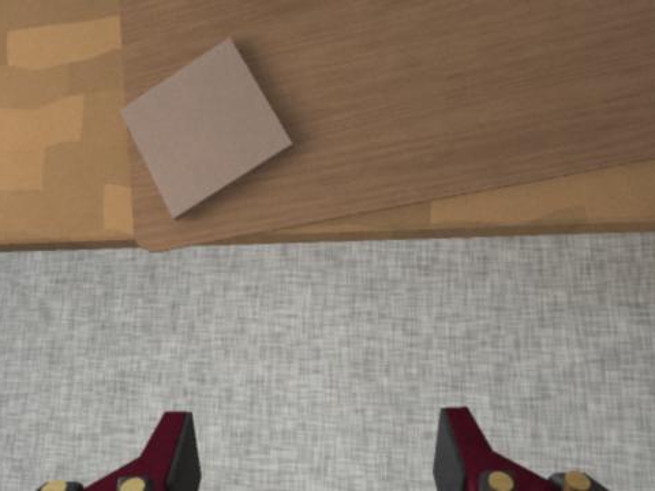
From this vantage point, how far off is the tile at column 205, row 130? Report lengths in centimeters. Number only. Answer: 26.2
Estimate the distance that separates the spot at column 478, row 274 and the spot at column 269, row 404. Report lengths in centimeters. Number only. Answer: 50.8
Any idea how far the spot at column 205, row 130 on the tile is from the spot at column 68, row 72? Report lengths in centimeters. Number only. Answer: 9.9
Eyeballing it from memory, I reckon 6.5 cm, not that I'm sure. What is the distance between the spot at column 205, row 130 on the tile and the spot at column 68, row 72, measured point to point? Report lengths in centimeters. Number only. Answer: 9.9
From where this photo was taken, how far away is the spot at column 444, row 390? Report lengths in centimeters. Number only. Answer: 103.4
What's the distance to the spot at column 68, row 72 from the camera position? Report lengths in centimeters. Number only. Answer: 29.5
